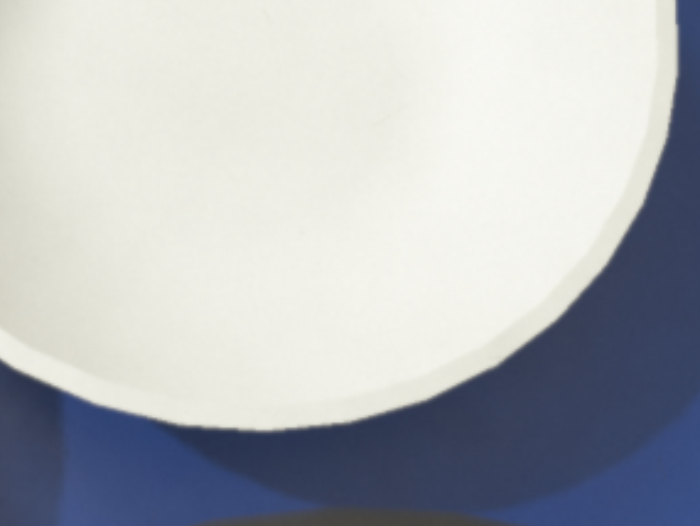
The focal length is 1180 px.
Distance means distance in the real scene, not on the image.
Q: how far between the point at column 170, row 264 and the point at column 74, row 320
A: 0.9 inches
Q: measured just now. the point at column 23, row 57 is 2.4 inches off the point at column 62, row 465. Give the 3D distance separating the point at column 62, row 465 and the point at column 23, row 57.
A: 2.4 inches
